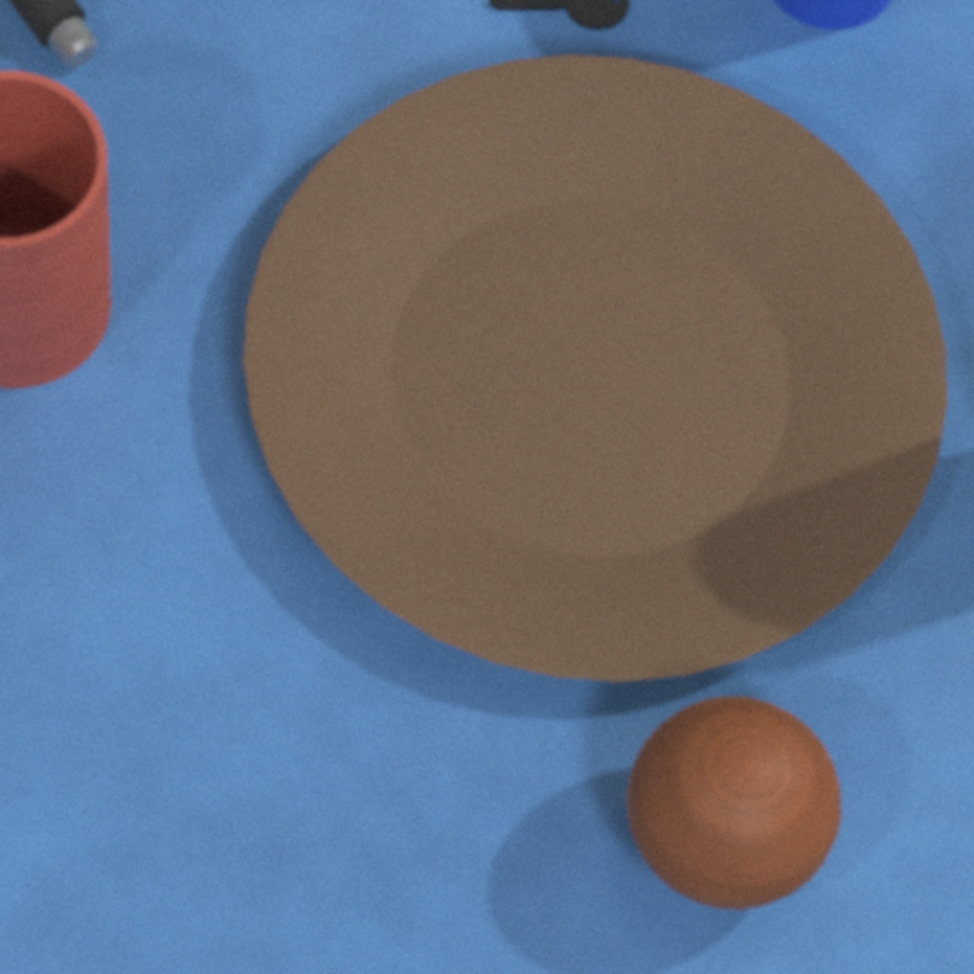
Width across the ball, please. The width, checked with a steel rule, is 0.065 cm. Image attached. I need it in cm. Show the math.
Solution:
0.065 cm can't be right, so I'll go by the picture.
Depth ≈ 108.3 cm
Edges: (628, 802), (841, 802)
Size in pixels = 841 - 628 = 213 px
Focal length ≈ 3500 px
Actual size = depth * size in pixels / focal length = 108.3 * 213 / 3500 = 6.6 cm
